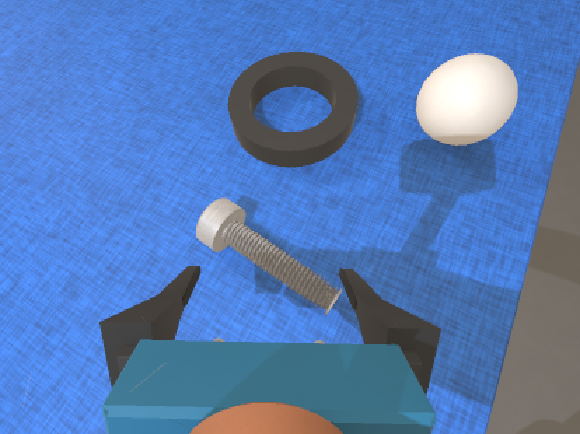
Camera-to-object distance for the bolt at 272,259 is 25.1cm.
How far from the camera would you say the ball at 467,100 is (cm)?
around 26.8cm
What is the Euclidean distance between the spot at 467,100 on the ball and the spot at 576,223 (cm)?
around 111.1cm
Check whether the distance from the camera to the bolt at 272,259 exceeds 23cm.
yep
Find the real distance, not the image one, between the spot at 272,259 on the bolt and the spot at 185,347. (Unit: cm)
around 14cm
